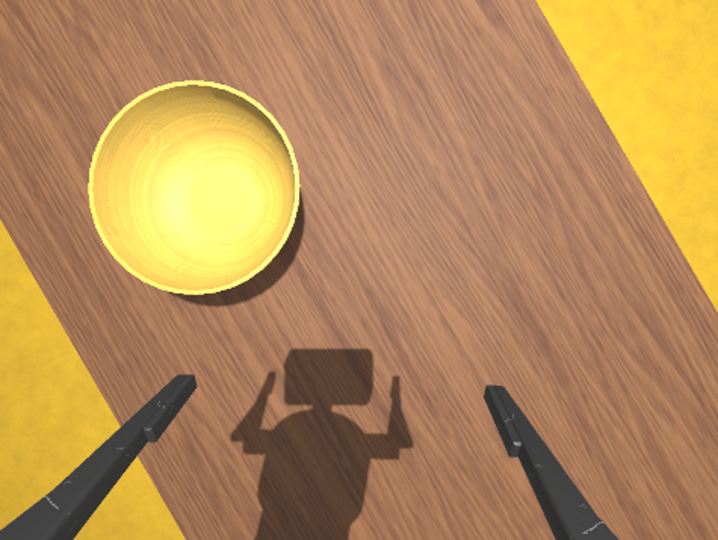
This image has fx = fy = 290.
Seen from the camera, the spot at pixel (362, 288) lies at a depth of 26 cm.
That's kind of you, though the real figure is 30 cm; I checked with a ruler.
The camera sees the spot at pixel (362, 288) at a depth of 30 cm.
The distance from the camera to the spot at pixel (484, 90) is 29 cm.
